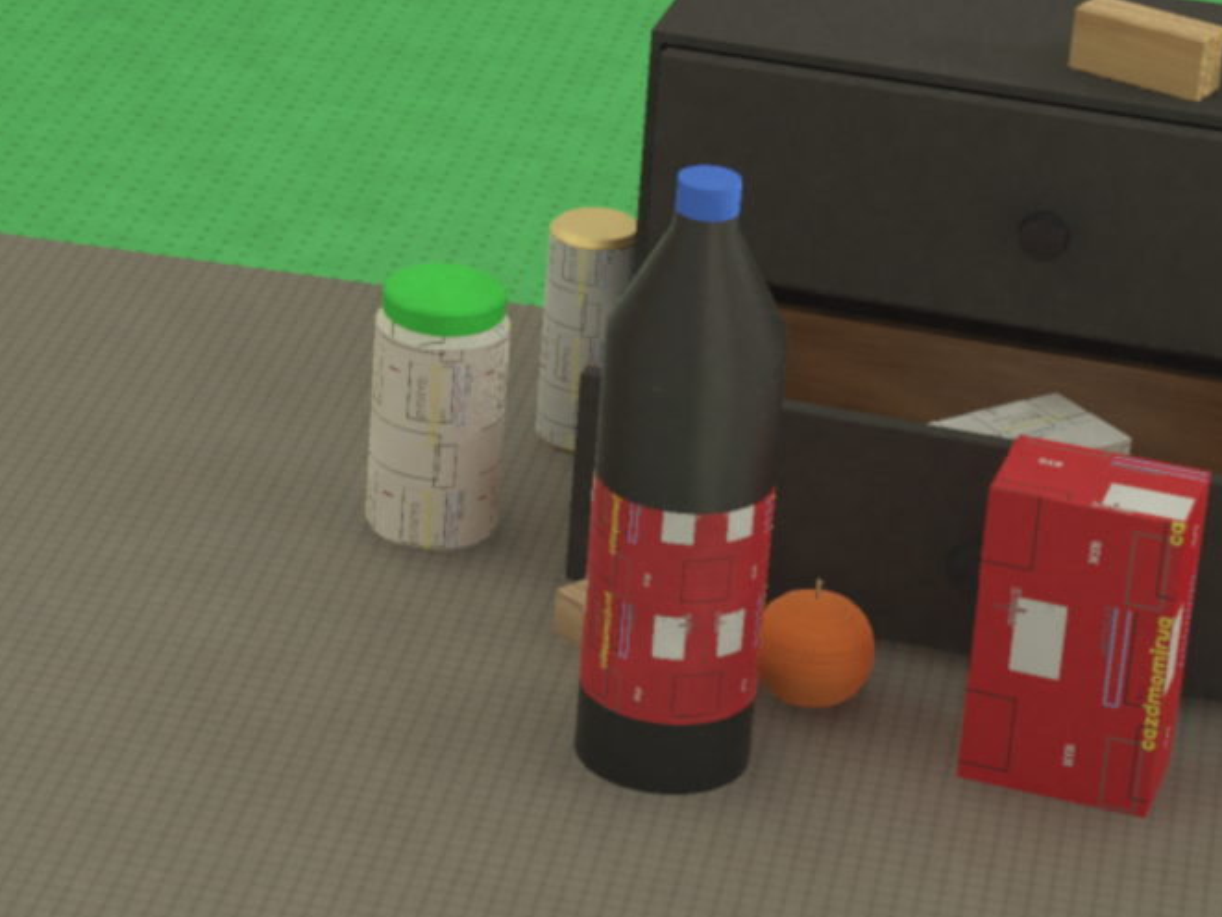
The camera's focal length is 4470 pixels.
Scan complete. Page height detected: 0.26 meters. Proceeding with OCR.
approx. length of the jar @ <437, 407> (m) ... 0.16
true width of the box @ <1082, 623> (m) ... 0.1
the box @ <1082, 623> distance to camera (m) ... 2.17
